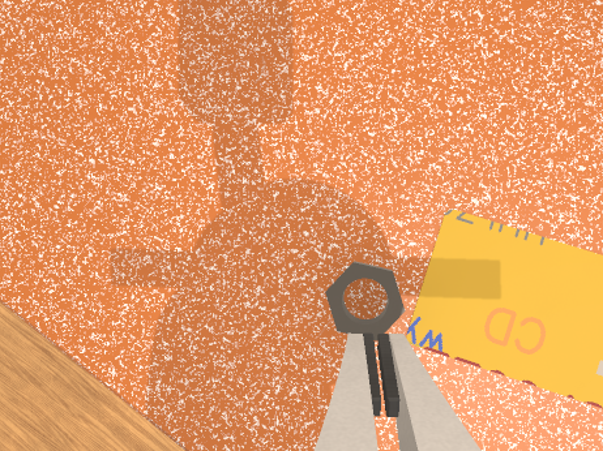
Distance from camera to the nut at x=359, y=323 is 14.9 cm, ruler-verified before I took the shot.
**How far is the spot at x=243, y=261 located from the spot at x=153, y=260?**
around 2.7 cm

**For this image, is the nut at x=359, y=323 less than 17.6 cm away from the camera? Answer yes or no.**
yes

